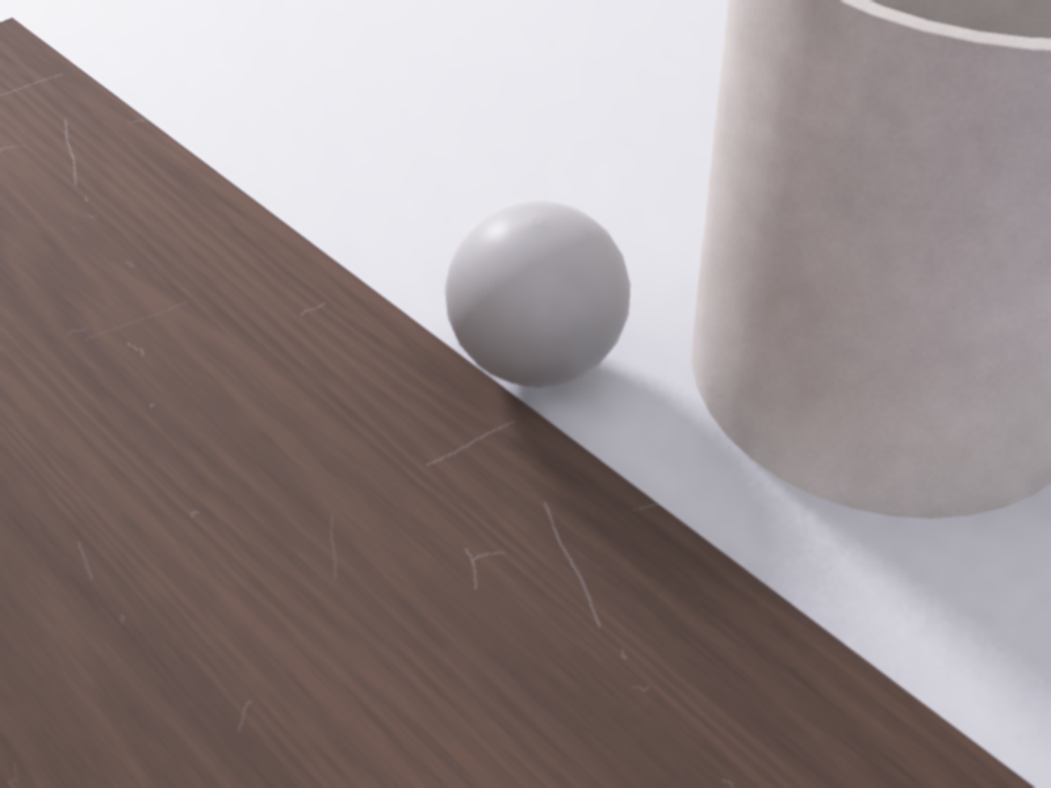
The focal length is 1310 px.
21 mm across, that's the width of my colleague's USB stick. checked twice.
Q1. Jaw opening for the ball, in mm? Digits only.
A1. 39

